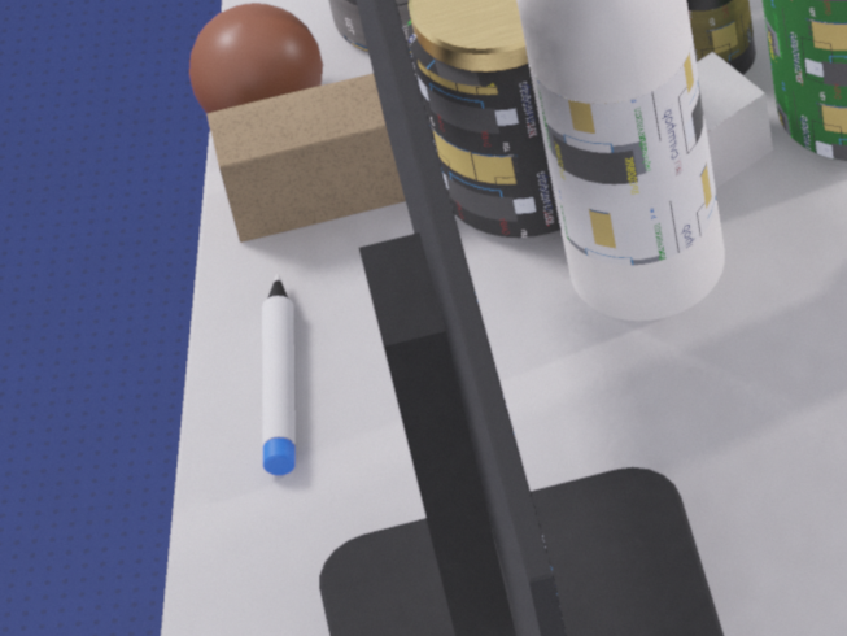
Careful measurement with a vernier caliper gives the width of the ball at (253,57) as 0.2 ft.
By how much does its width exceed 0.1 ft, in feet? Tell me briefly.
That would be 0.1 ft.
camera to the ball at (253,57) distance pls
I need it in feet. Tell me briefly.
The camera is 6.5 ft from the ball at (253,57).
